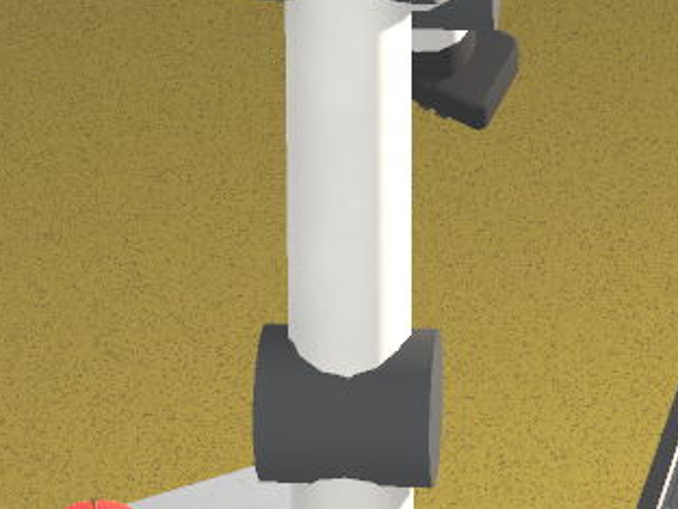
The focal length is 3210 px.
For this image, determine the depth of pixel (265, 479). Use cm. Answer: 173cm
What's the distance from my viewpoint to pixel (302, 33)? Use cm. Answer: 166cm
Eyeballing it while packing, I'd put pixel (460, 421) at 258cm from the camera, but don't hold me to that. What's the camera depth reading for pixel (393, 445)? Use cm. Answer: 170cm
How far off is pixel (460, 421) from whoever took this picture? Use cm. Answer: 393cm
